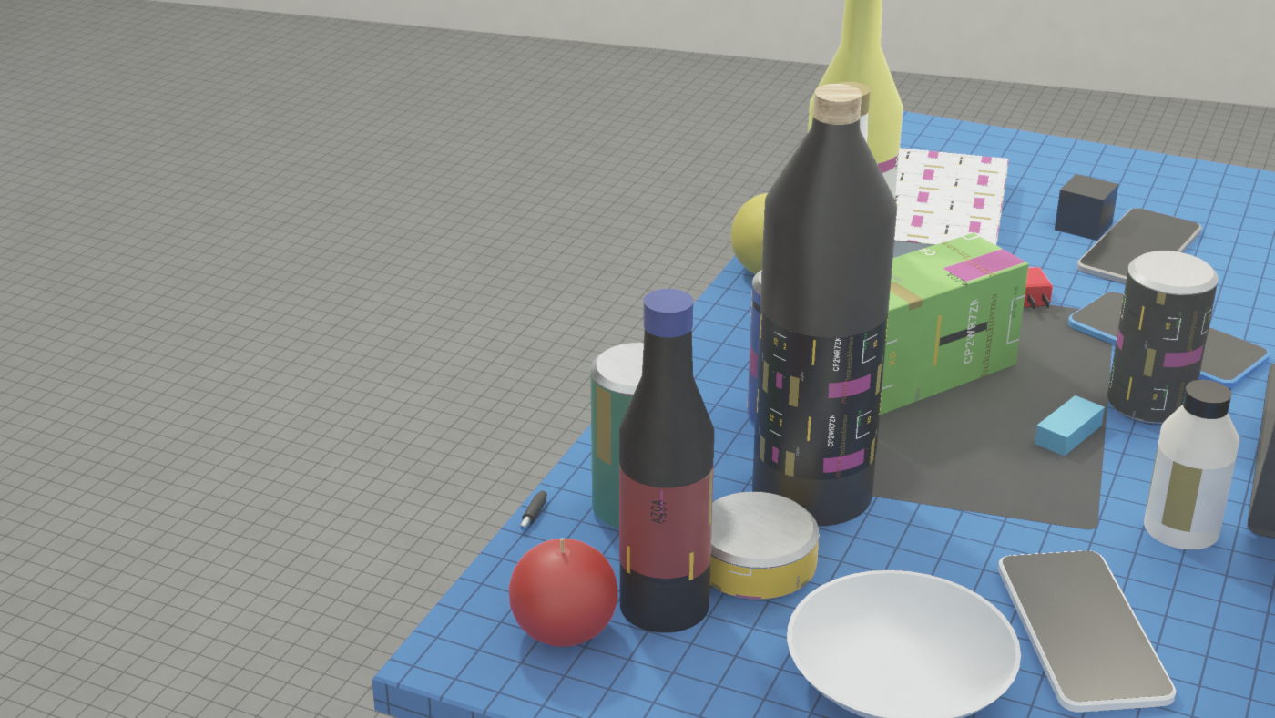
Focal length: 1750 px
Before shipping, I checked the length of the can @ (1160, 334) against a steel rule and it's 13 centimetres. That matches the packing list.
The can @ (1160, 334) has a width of 6 centimetres.
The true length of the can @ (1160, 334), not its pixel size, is 13 centimetres.
